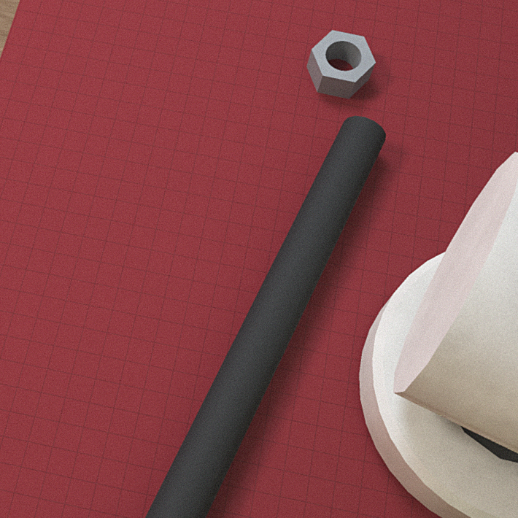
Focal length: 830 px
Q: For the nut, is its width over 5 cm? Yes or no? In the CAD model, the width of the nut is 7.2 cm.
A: Yes.
